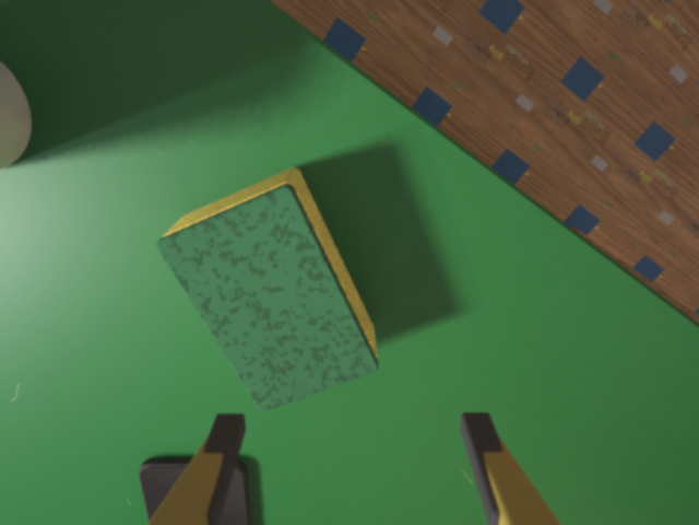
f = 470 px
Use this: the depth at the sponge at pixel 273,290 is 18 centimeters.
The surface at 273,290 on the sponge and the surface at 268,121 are 6.7 centimeters apart.
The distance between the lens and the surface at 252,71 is 18 centimeters.
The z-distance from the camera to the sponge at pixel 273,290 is 18 centimeters.
